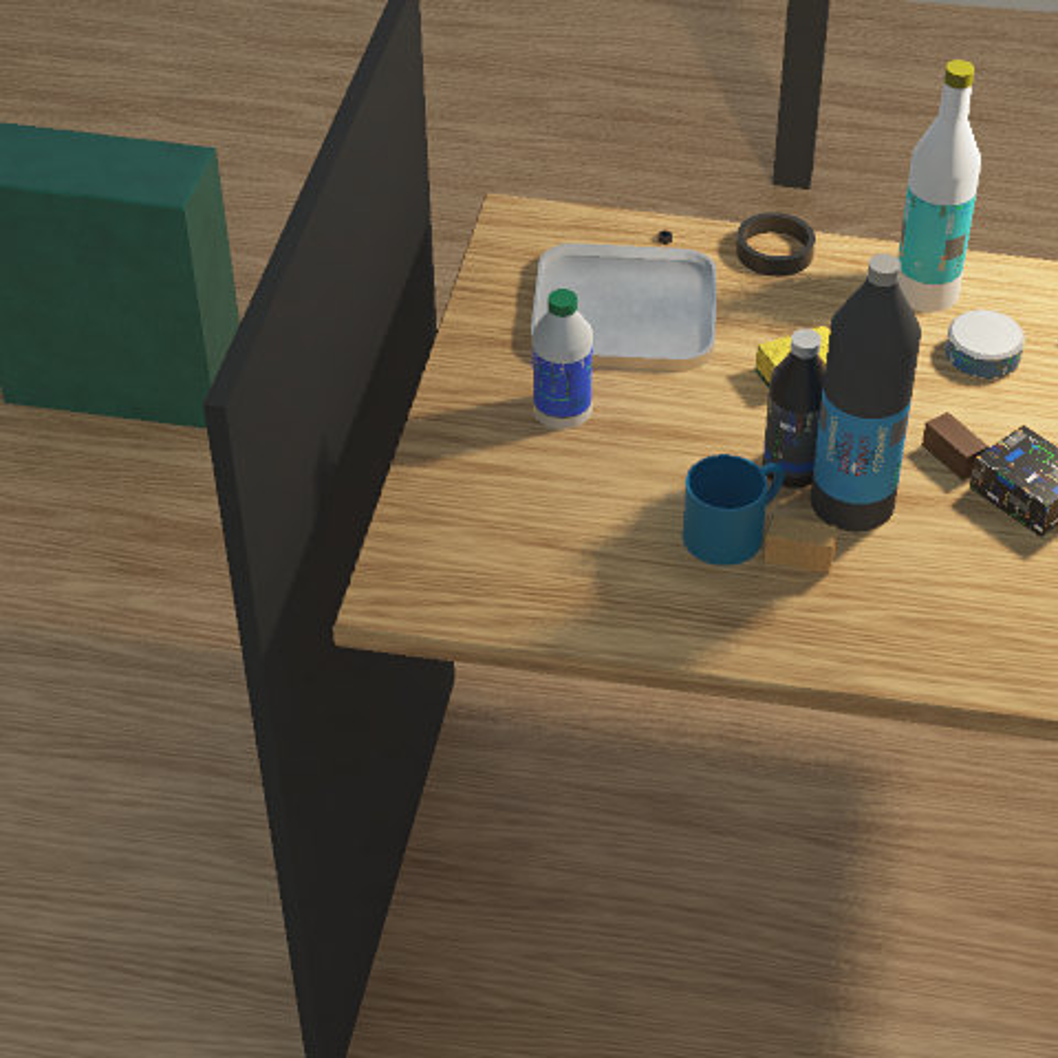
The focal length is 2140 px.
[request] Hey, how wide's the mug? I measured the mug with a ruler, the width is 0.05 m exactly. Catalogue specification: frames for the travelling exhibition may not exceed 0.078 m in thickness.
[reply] 0.05 m
